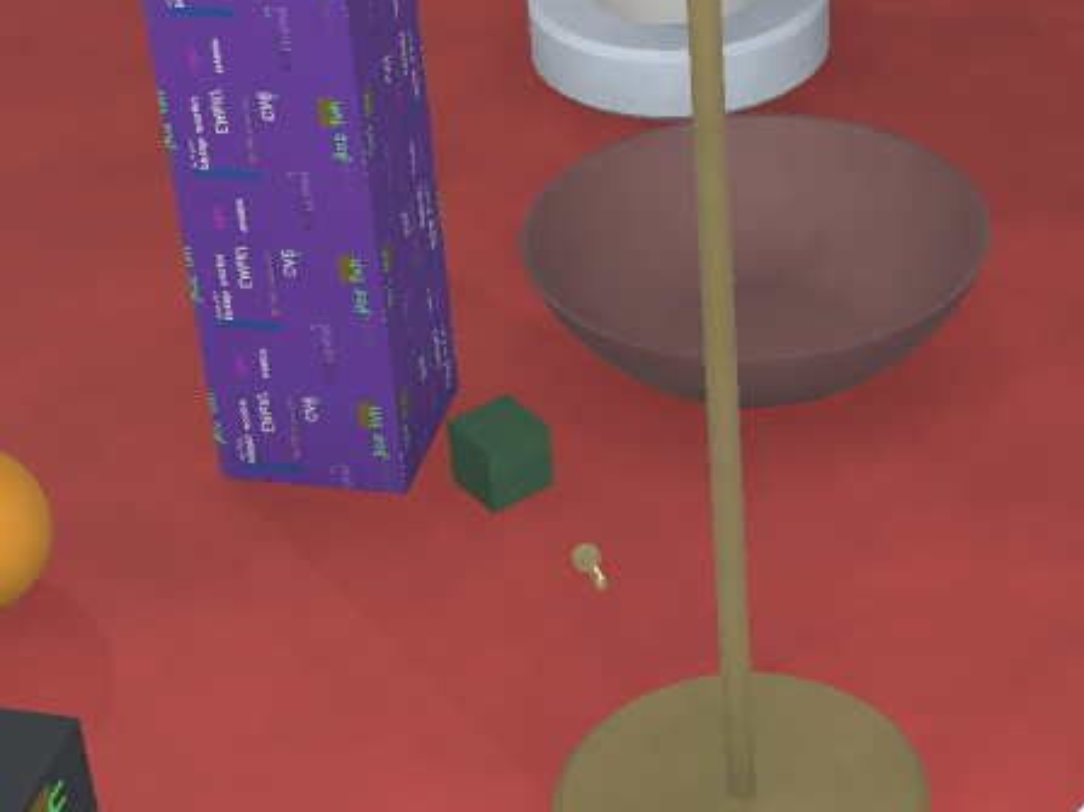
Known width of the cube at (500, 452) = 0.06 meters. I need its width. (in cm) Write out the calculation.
Actual size ≈ 6.0 cm (from the question)
So the width is 6.0 cm.
